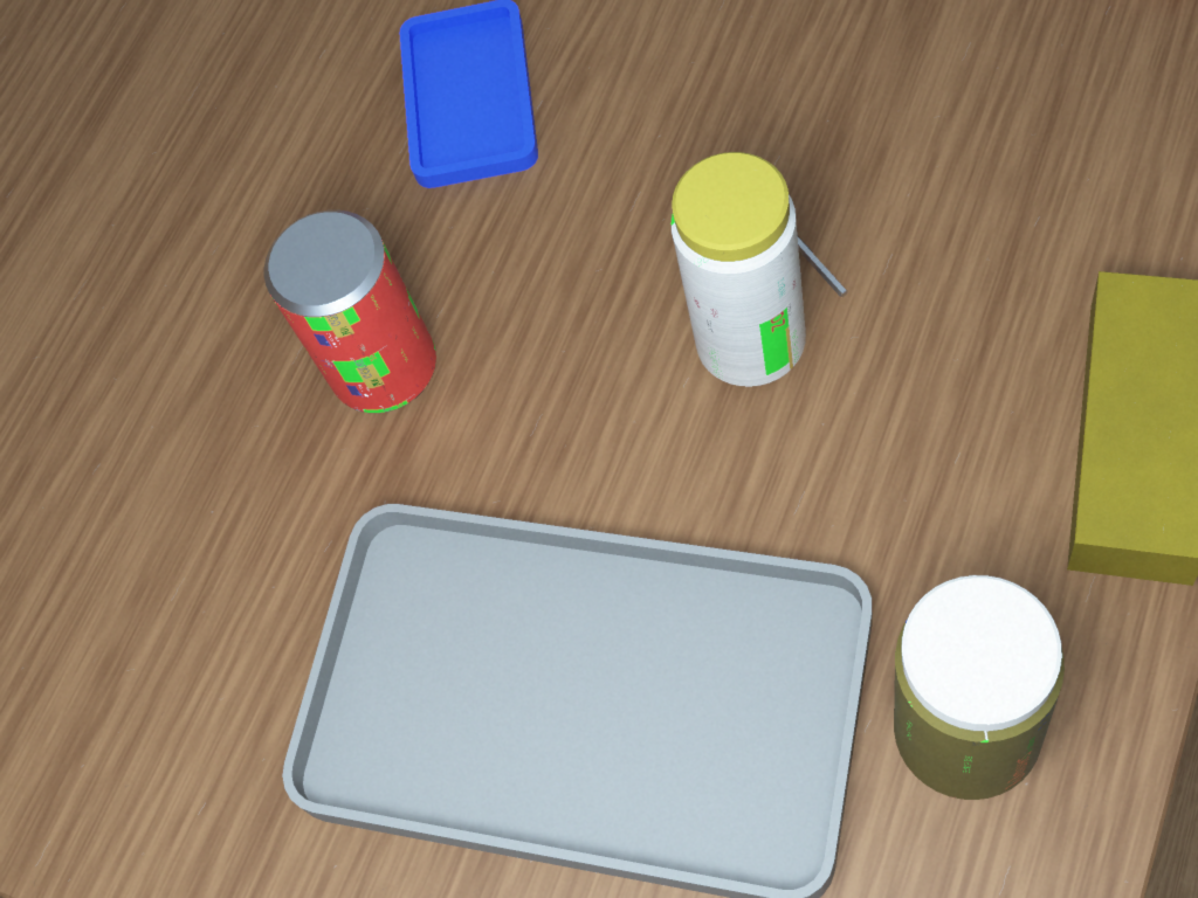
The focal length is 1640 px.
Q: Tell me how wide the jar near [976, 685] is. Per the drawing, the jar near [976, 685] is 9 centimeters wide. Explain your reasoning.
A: True span ~ 9.0 cm (your figure)
Answer: 9.0 cm
